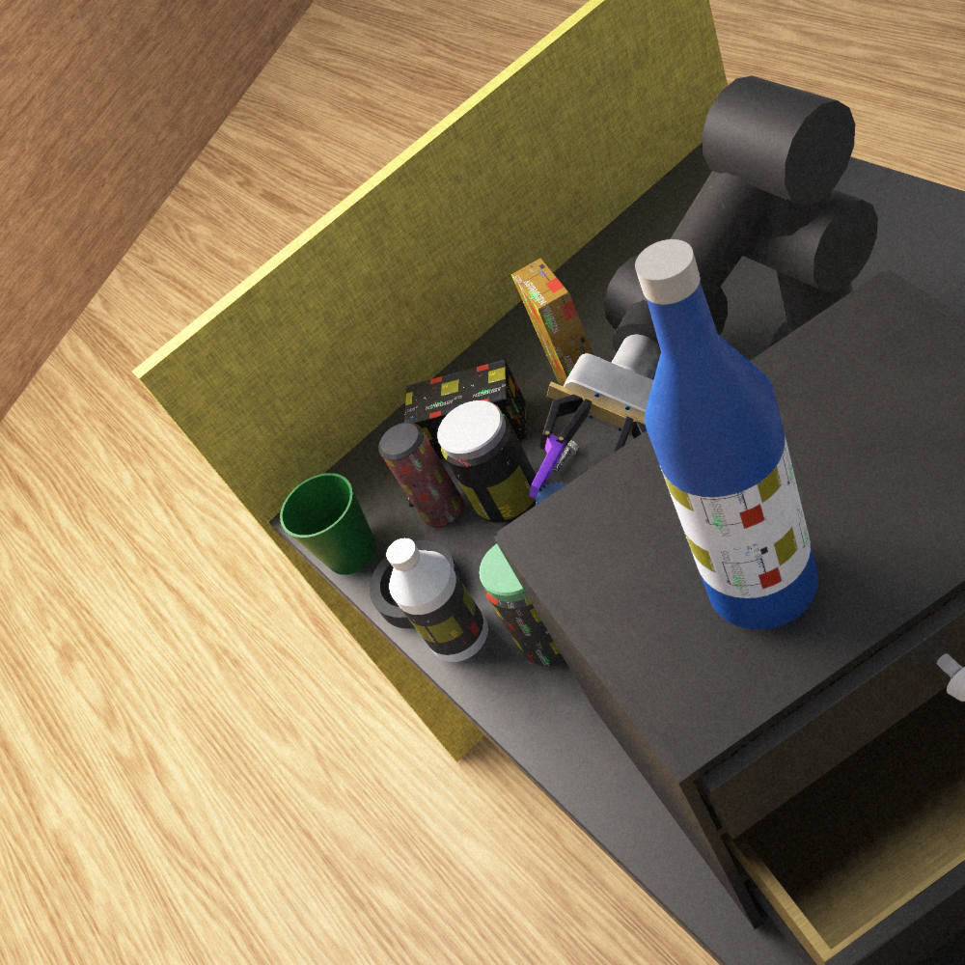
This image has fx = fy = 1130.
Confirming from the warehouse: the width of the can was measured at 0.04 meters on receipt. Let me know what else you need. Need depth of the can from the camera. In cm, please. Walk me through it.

Actual size ≈ 4.0 cm, as given
Opposite edges: (402, 487), (441, 462)
Size in pixels = √((441 - 402)² + (487 - 462)²) = 46 px
Depth = focal length · actual size / size in pixels = 1130 · 4.0 / 46 = 98.3 cm
